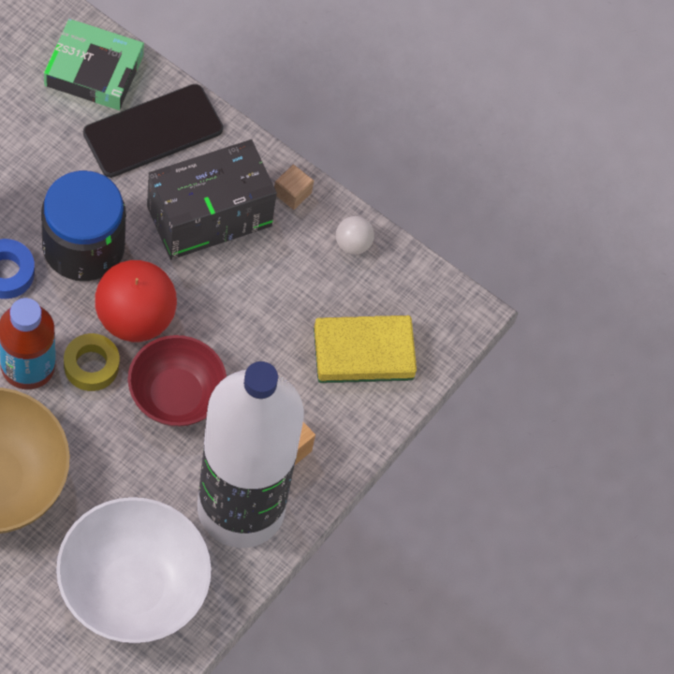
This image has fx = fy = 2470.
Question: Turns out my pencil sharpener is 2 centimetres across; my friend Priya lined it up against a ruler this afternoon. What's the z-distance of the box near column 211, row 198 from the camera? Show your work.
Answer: Physical span ≈ 13.0 cm
Endpoints: (152, 218), (270, 179)
Span in the image = √((270 − 152)² + (218 − 179)²) = 124 px
Distance = focal length × physical span ÷ span in the image = 2470 × 13.0 ÷ 124 = 259.0 cm
